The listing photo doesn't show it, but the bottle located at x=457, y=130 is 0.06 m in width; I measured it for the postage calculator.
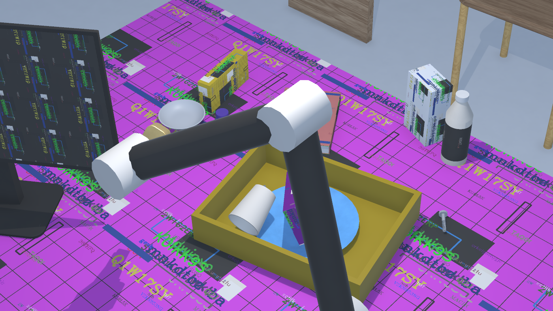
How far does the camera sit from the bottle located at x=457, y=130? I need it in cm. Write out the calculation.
Real size = 6.0 cm (your figure)
Endpoints: (444, 126), (471, 129)
Size in pixels = √((471 − 444)² + (129 − 126)²) = 27 px
Focal length ≈ 930 px
Distance = focal length × real size ÷ size in pixels = 930 × 6.0 ÷ 27 = 206.7 cm
